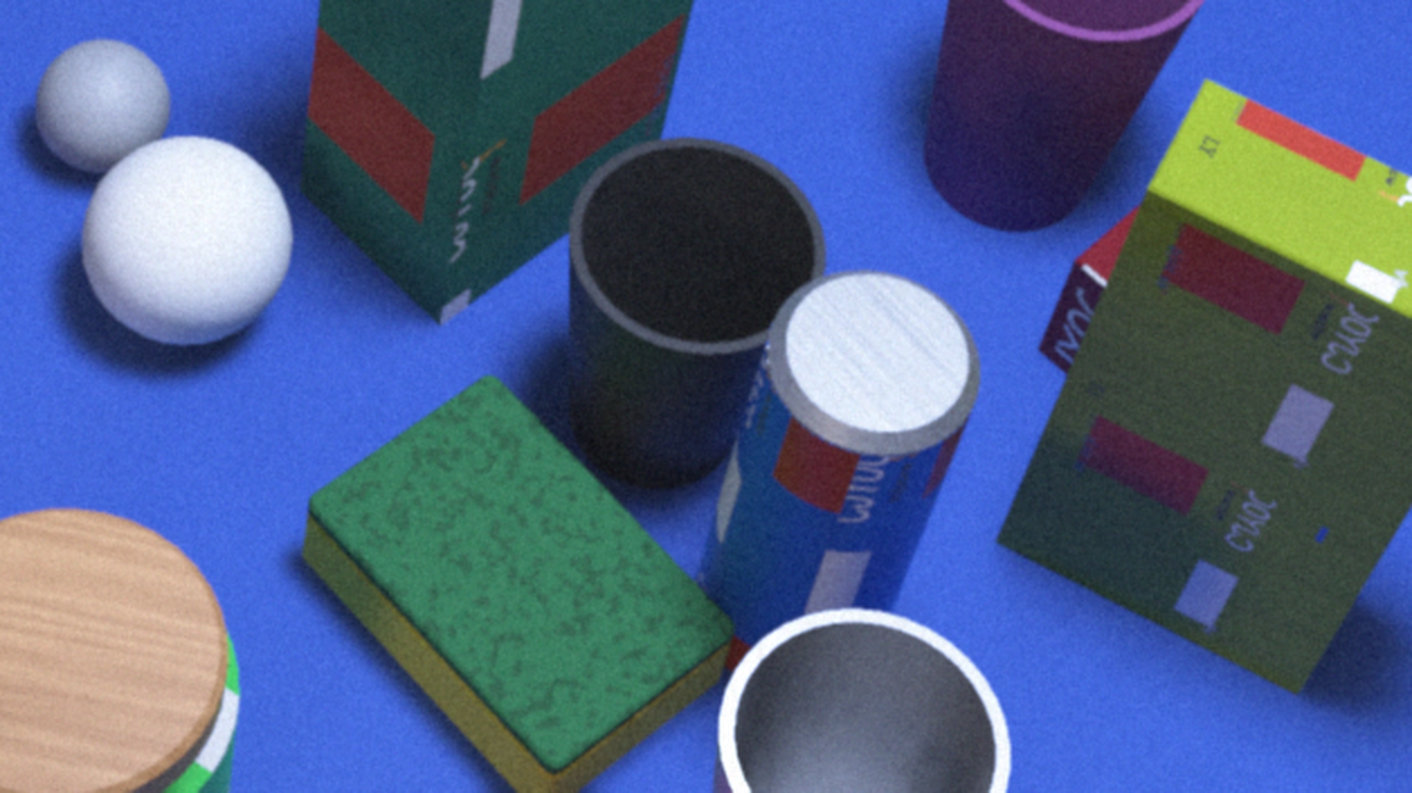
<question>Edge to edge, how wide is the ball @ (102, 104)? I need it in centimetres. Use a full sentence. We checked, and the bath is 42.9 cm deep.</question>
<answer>The true width of the ball @ (102, 104) is 3.7 cm.</answer>
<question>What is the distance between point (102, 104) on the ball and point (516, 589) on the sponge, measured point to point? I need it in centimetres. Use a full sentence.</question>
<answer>Measured point to point, point (102, 104) on the ball and point (516, 589) on the sponge are 18.5 cm apart.</answer>
